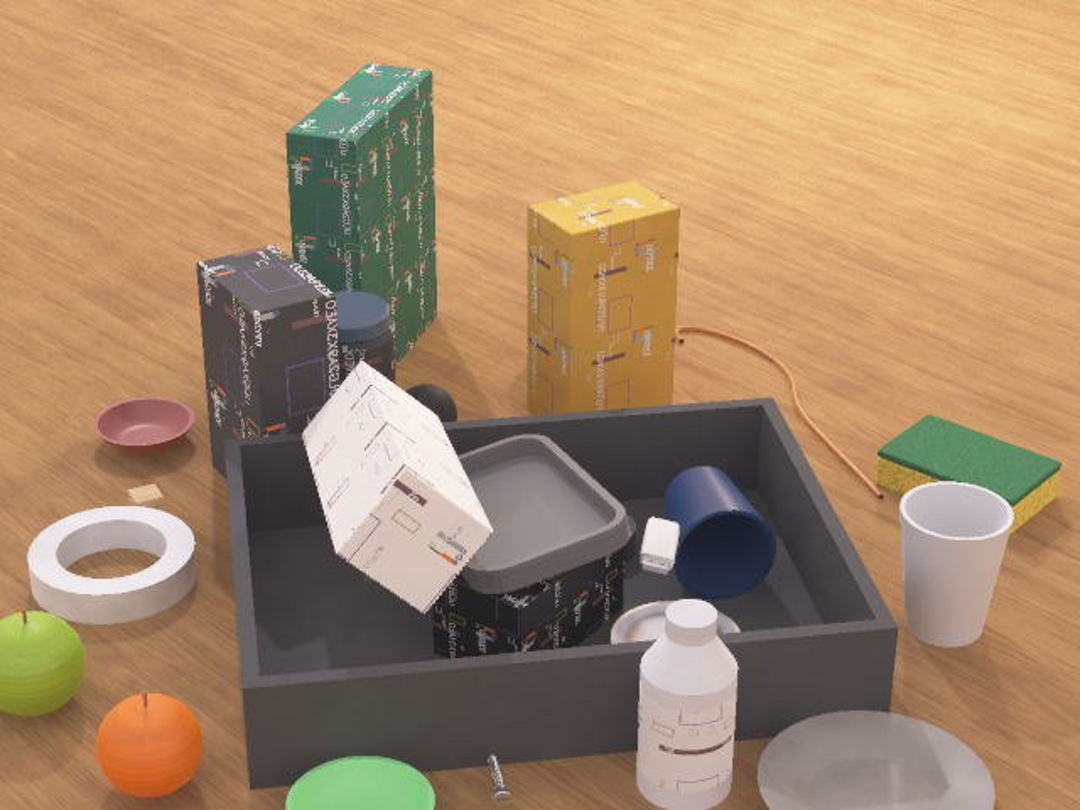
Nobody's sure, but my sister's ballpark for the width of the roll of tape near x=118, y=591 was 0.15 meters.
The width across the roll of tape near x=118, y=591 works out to 0.11 meters.
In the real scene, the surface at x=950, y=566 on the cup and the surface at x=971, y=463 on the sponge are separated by 0.21 meters, point to point.
